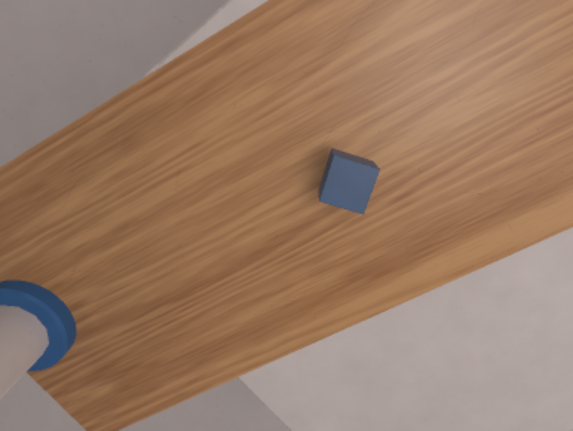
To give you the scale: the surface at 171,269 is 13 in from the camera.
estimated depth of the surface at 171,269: 13 in.
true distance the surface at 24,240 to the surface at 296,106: 8.7 in.
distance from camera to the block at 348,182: 10.7 in.
